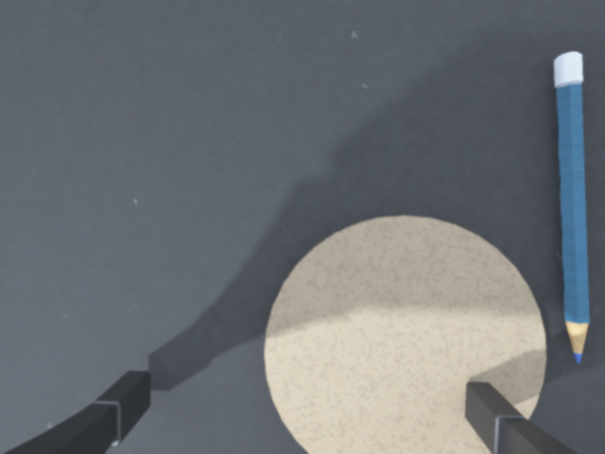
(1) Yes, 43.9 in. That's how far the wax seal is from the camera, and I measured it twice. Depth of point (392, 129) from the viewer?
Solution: Point (392, 129) is at a depth of 5 in.
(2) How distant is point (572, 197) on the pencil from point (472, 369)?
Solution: The distance from point (572, 197) on the pencil to point (472, 369) is 2.6 in.
